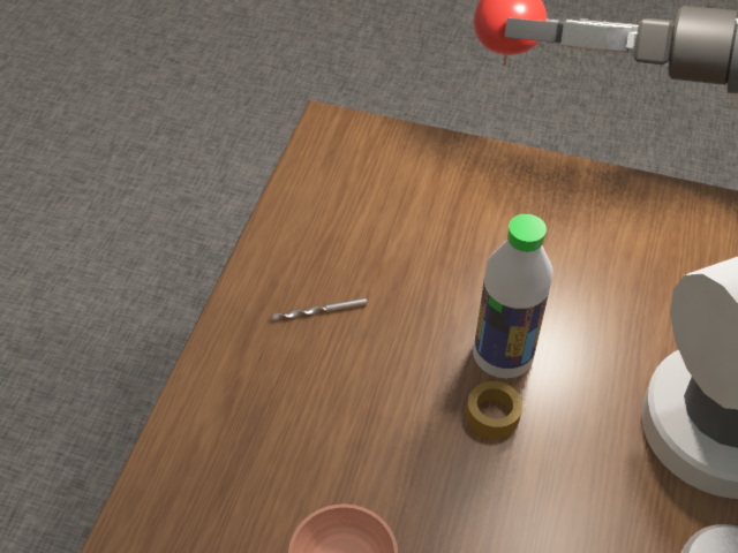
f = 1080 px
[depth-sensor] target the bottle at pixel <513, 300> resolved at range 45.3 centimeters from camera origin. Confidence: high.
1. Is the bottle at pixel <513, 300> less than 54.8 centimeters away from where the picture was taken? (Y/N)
Y
